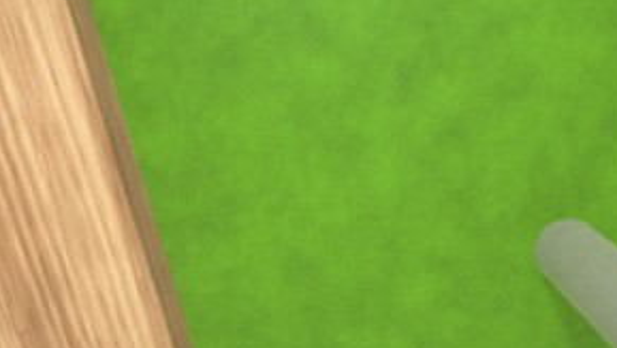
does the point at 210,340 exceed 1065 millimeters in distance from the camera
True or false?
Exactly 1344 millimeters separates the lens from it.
True

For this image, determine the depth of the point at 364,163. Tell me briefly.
1294 millimeters from the camera.

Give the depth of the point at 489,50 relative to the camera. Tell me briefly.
That's 1266 millimeters.

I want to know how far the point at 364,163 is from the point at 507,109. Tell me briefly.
I get 223 millimeters.

